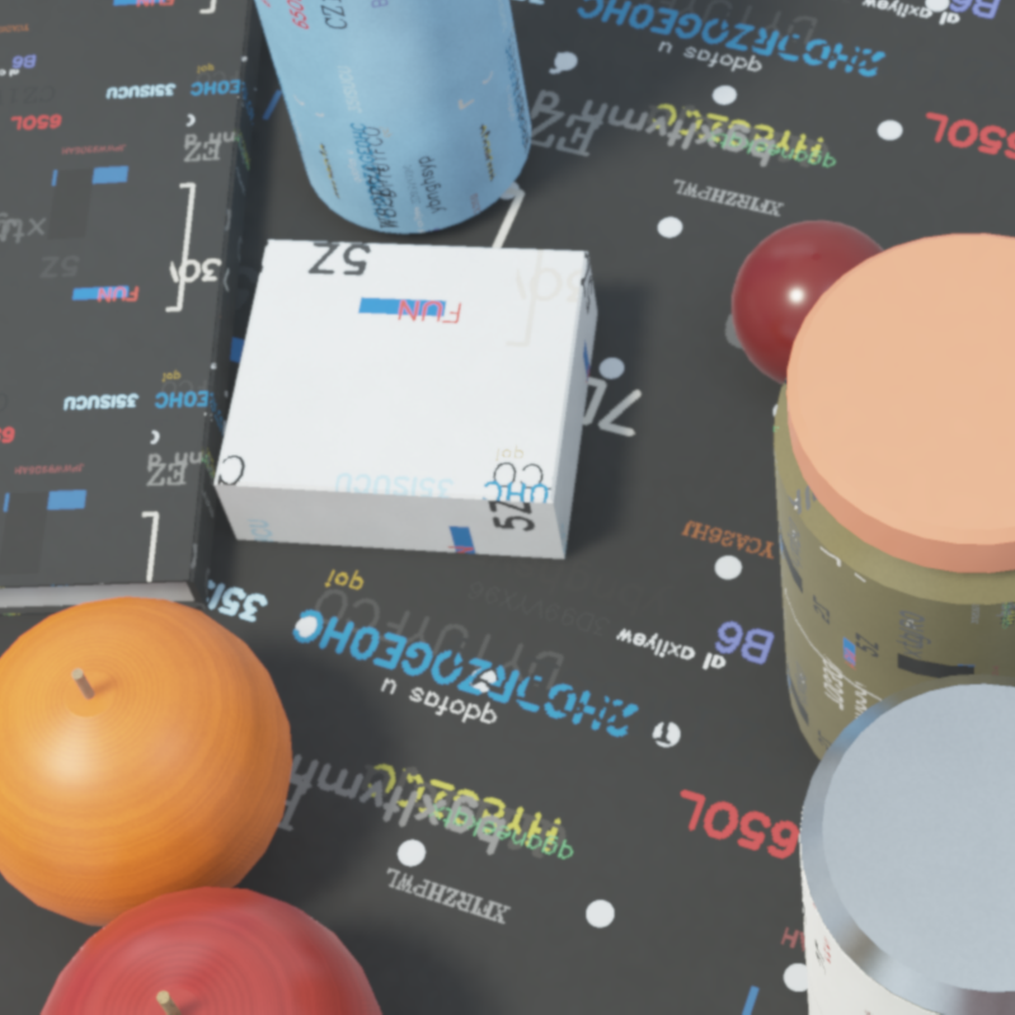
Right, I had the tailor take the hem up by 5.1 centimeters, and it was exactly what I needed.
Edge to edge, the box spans 9 centimeters.
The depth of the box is 63 centimeters.
